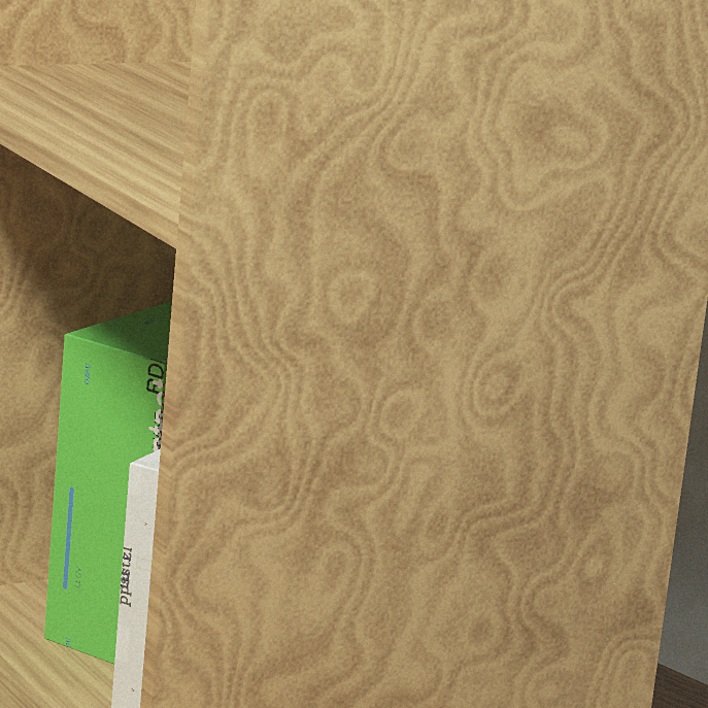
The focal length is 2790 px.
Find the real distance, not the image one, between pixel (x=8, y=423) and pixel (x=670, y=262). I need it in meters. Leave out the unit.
0.4
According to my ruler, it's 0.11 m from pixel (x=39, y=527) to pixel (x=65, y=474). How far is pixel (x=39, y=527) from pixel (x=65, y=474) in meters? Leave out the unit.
0.11
